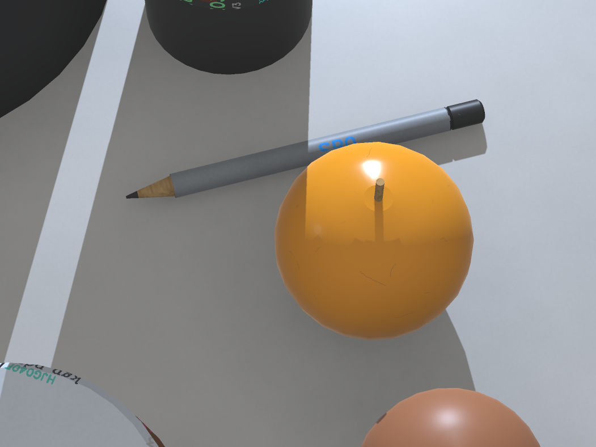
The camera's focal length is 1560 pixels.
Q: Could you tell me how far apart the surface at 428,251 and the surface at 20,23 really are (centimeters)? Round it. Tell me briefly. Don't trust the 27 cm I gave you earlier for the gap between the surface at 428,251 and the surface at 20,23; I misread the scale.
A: About 15 cm, straight-line.
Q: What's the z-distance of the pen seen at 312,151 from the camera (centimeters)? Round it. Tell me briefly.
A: Somewhere near 53 cm.
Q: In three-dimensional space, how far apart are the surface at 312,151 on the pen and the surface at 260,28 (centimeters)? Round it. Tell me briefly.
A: About 5 cm, straight-line.
